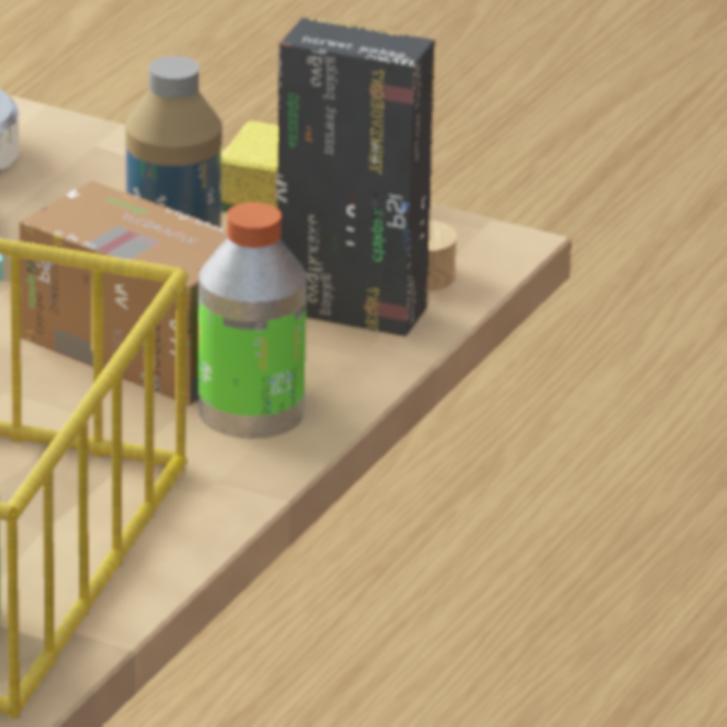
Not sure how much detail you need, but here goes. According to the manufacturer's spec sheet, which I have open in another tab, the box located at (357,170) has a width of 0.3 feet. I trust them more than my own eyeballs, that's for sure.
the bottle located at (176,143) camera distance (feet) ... 11.1
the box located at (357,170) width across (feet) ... 0.3
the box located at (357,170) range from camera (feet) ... 10.8
